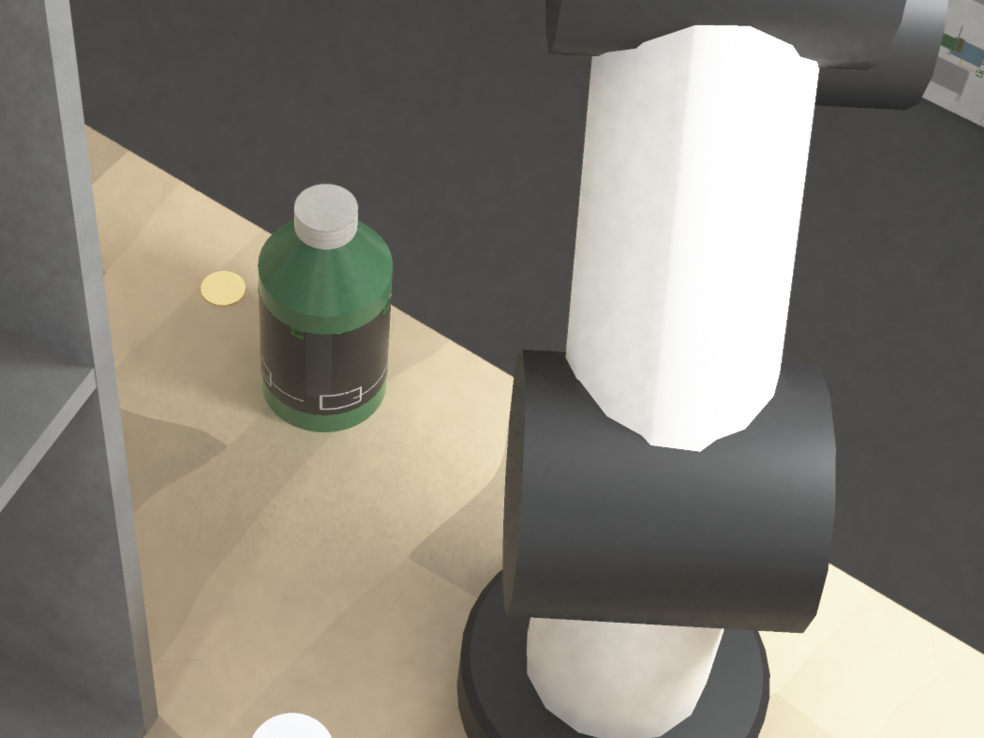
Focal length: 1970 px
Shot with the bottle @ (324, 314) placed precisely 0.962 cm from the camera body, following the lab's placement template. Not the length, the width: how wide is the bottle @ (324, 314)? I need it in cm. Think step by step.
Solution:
0.962 cm can't be right, so I'll go by the picture.
Distance from the camera ≈ 96.2 cm
Opposite edges: (259, 308), (390, 308)
Size in pixels = 390 - 259 = 131 px
Real size = distance from the camera * size in pixels / focal length = 96.2 * 131 / 1970 = 6.4 cm
